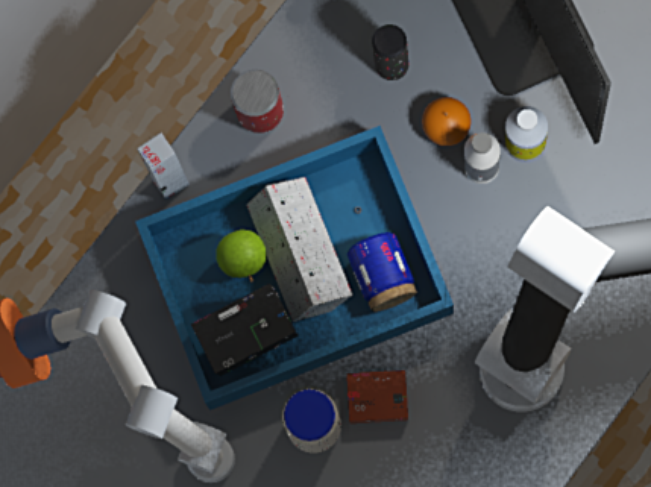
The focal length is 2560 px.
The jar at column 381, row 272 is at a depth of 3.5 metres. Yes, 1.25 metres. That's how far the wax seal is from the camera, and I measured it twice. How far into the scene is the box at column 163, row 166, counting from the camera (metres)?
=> About 3.46 metres
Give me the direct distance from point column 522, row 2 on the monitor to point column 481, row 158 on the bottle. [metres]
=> About 0.26 metres
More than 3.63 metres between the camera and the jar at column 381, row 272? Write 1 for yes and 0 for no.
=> 0
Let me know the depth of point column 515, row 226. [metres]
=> About 3.58 metres
